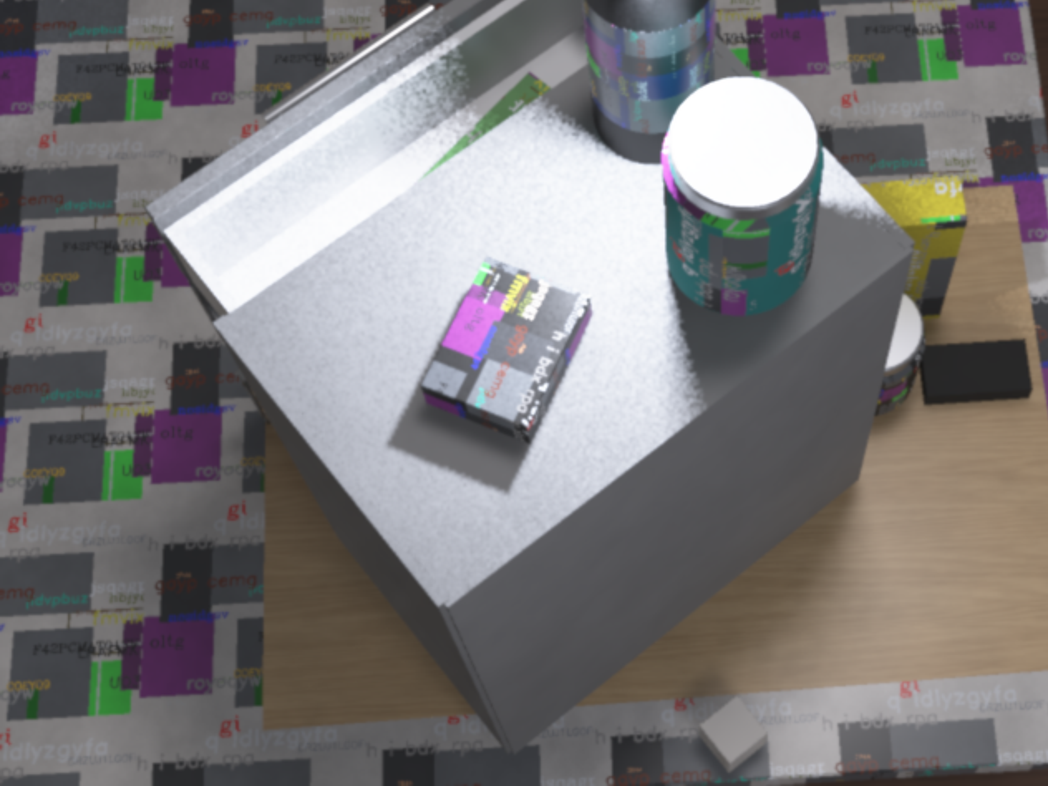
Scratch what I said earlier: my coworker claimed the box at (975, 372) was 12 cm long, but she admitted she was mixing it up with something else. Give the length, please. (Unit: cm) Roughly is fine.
9 cm or so.
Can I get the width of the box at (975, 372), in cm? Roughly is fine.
5 cm
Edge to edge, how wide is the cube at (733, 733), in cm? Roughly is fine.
Close to 4 cm.
